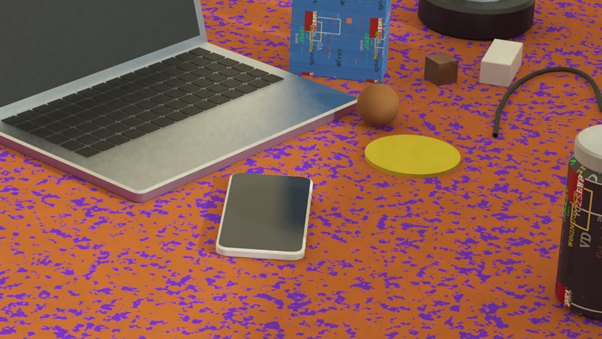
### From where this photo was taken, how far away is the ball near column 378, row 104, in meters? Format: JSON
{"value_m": 1.98}

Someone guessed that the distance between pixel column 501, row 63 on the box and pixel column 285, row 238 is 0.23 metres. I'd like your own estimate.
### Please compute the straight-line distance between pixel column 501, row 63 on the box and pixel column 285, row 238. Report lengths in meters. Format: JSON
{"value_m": 0.43}

